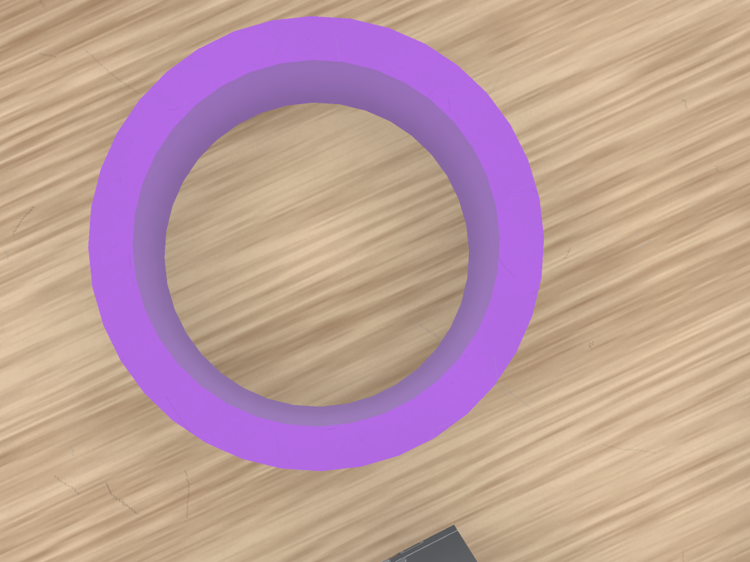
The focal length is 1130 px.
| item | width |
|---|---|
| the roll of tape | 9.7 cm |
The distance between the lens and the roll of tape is 25.8 cm.
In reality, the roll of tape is 9.7 cm wide.
